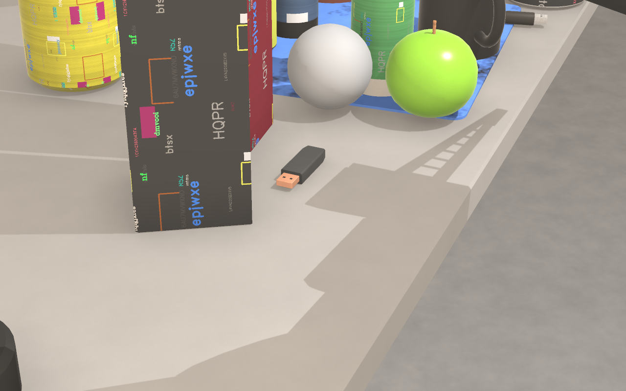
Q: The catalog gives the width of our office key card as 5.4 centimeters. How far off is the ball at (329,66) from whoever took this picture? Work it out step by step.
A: True size: about 6.5 cm
Endpoints: (287, 66), (371, 66)
Size in pixels = 371 - 287 = 84 px
Focal length: about 1090 px
Distance = focal length * true size / size in pixels = 1090 * 6.5 / 84 = 84.3 cm
